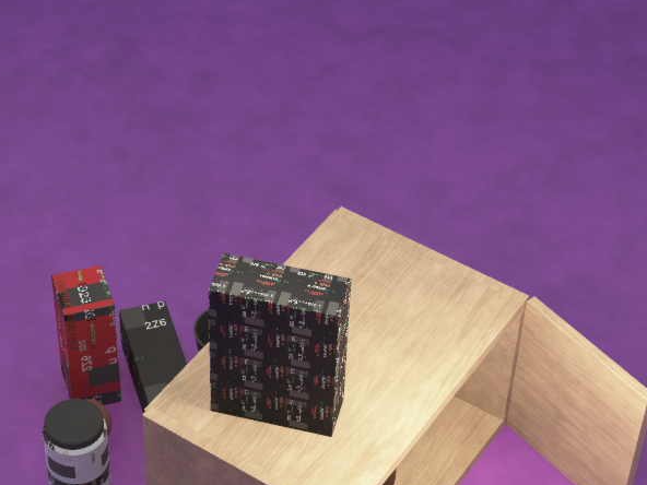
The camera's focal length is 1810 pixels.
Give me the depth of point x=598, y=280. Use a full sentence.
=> Along the camera's viewing axis, point x=598, y=280 is 8.8 ft out.
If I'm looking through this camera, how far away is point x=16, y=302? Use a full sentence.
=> Along the camera's viewing axis, point x=16, y=302 is 8.6 ft out.
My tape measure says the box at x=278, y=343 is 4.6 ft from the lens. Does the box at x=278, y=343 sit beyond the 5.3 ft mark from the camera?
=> no
